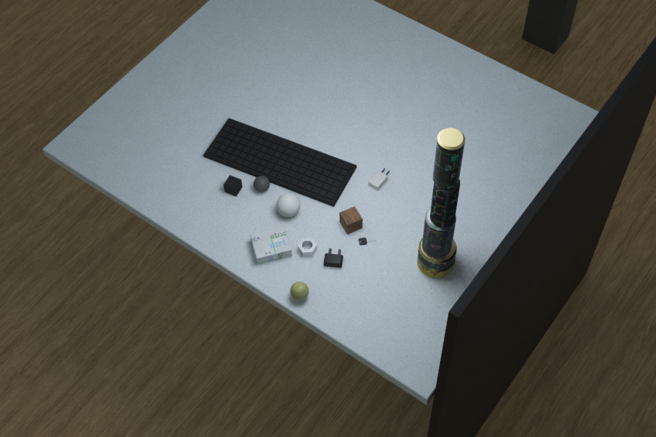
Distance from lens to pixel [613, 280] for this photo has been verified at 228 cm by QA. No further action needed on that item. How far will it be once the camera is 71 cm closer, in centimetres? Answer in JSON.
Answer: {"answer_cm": 157}
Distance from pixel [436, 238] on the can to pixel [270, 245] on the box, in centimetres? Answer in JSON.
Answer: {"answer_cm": 30}
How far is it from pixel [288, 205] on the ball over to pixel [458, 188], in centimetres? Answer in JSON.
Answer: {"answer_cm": 36}
